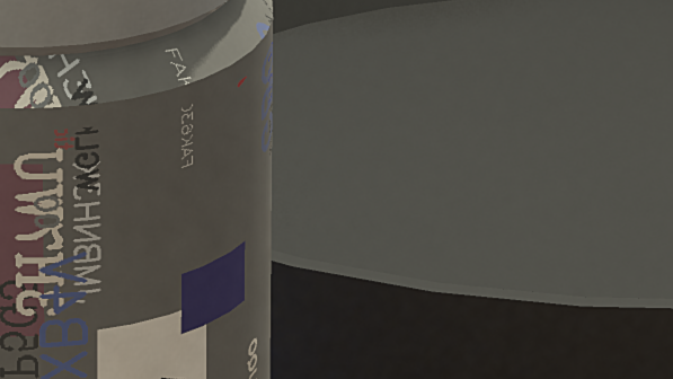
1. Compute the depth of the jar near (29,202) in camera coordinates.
631 millimeters
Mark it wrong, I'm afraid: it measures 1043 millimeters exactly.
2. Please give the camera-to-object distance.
1043 millimeters
